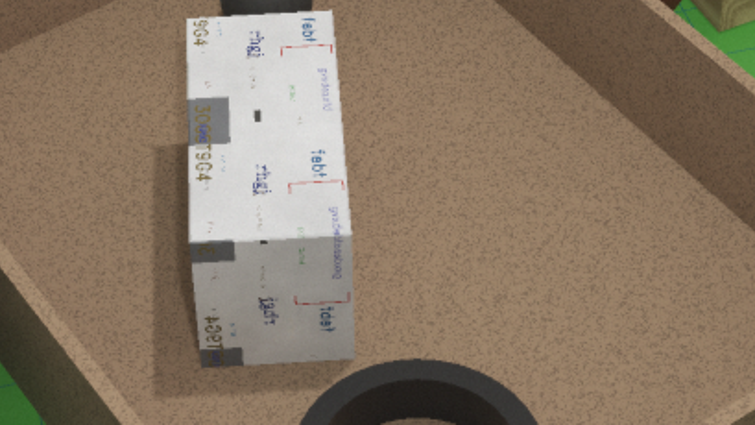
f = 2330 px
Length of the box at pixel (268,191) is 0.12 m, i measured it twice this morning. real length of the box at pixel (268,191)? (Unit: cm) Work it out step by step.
Physical size = 12.0 cm (given)
There's nothing to calculate: the length is 12.0 cm.
